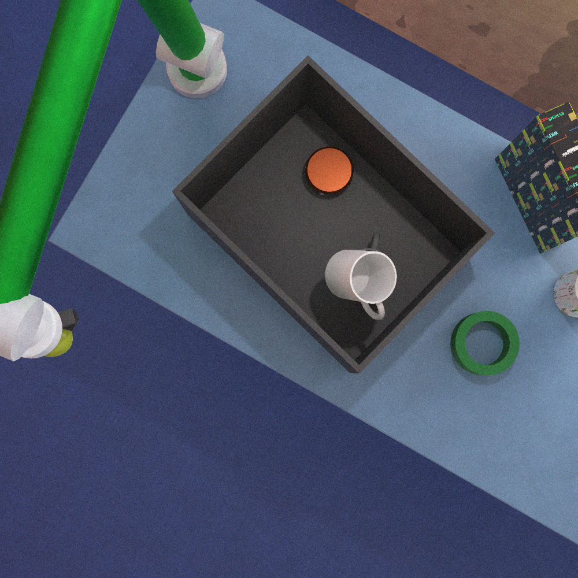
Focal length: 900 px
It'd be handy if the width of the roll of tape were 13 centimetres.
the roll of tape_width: 12 centimetres.
